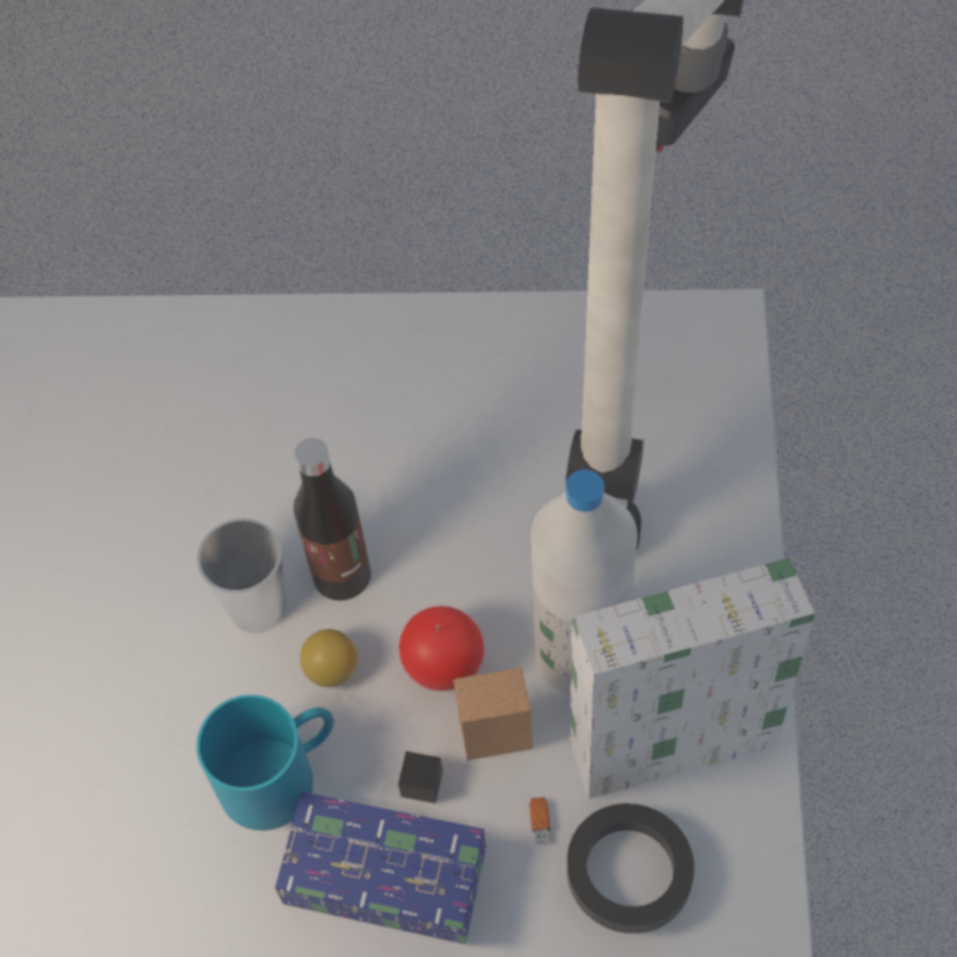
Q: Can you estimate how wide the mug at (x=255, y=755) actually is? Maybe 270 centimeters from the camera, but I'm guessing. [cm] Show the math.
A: Depth ≈ 143.3 cm
Opposite edges: (197, 739), (312, 776)
Apparent span = √((312 - 197)² + (776 - 739)²) = 121 px
Focal length ≈ 1570 px
Physical span = depth × apparent span / focal length = 143.3 × 121 / 1570 = 11.0 cm
